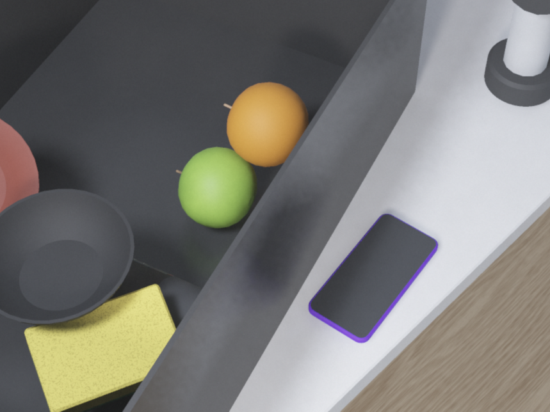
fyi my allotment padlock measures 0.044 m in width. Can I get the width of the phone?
0.068 m wide.
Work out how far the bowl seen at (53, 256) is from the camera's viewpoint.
I'd say 0.938 m.
